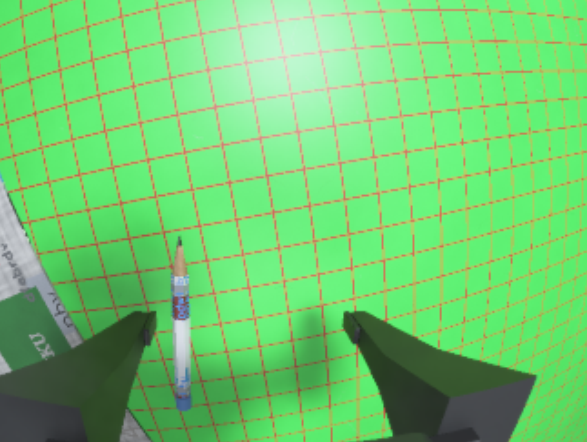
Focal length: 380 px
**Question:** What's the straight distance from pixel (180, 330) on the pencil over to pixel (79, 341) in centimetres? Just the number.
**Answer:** 6.5

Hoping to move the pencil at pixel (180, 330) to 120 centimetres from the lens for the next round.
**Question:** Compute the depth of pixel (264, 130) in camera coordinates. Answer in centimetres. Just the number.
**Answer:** 18.1

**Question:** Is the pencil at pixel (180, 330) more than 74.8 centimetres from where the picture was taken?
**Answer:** no

